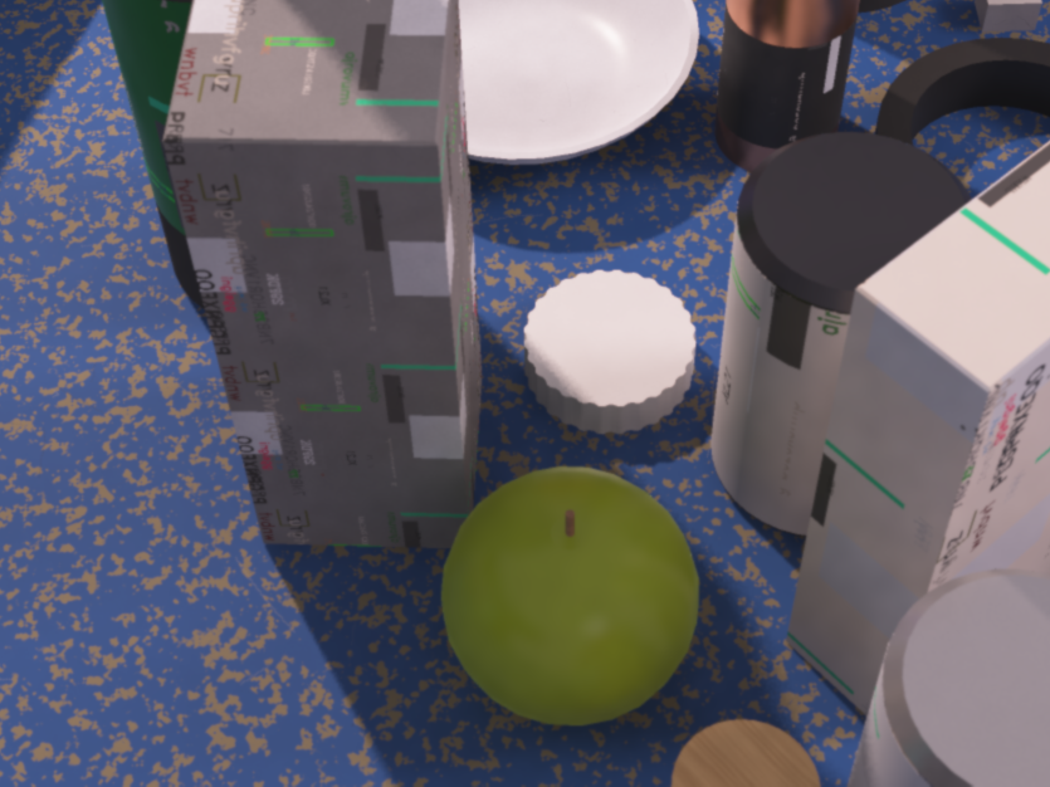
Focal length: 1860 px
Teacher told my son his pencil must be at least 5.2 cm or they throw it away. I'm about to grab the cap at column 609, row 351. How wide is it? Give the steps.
Distance ≈ 61.3 cm
Edges: (525, 352), (694, 352)
Size in the image = 694 - 525 = 169 px
Real size = distance × size in the image / focal length = 61.3 × 169 / 1860 = 5.6 cm
